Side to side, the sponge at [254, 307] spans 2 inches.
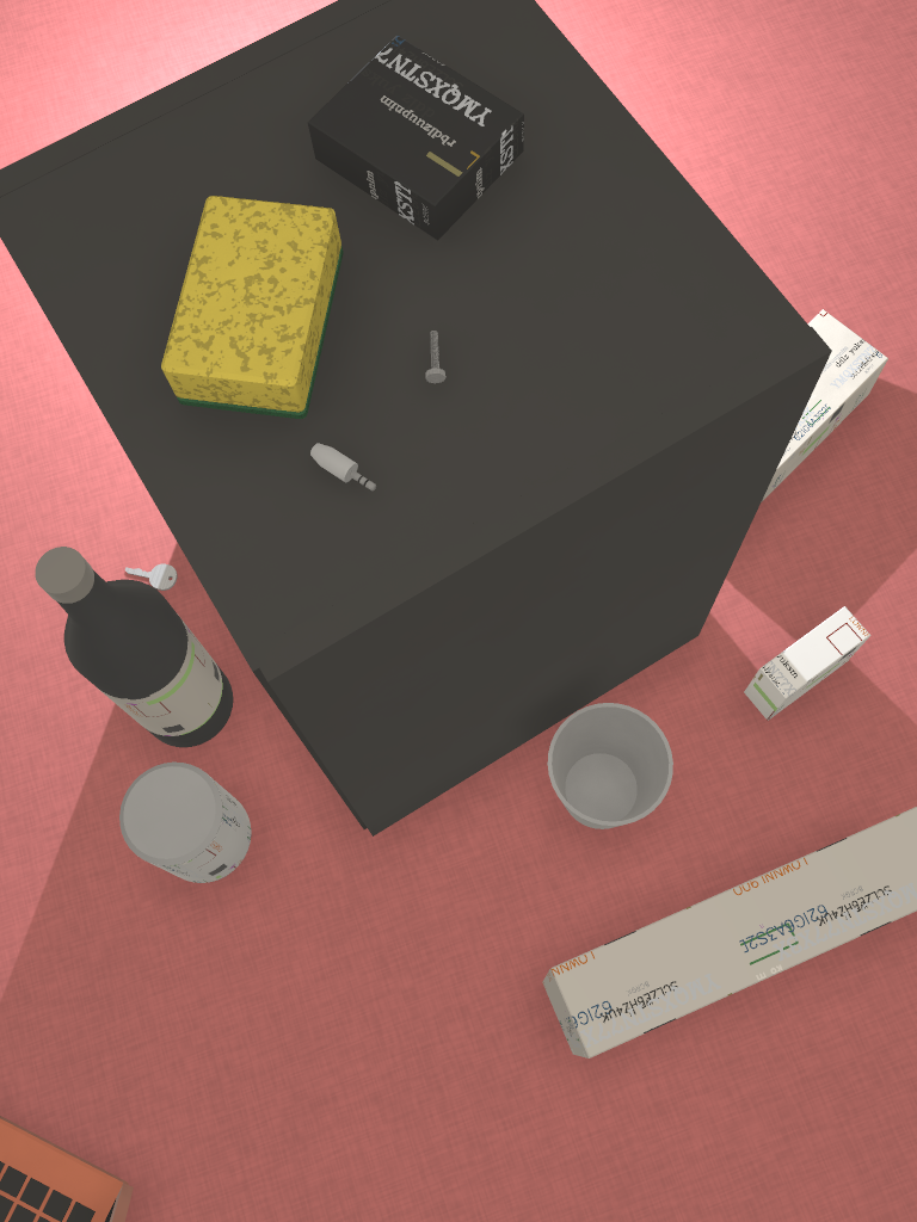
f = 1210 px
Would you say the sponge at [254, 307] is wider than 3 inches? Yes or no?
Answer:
No.
